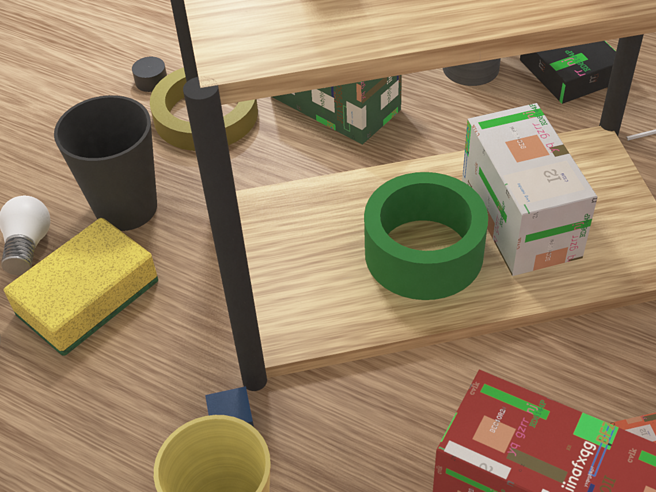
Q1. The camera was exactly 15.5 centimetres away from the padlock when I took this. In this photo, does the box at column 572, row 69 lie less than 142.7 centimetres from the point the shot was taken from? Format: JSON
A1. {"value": true}

